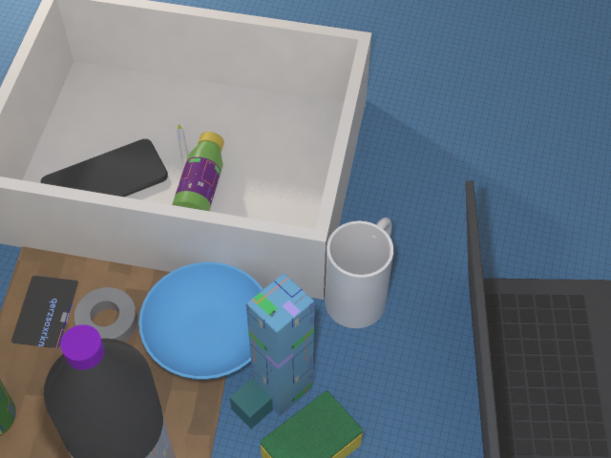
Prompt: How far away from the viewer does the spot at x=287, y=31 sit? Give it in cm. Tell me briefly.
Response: 120.4 cm from the camera.

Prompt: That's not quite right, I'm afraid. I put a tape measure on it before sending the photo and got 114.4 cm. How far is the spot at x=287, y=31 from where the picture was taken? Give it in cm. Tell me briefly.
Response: 114.4 cm, going by the figure you gave.

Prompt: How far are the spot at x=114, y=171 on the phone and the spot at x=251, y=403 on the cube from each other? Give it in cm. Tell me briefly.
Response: 33.8 cm

